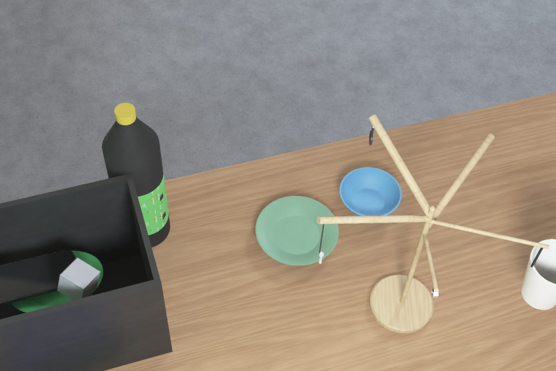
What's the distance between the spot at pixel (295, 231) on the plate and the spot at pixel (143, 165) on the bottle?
33.2cm

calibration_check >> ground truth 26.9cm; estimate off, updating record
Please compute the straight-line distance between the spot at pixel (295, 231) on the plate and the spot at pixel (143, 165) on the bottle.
26.9cm

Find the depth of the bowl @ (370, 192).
121.6cm

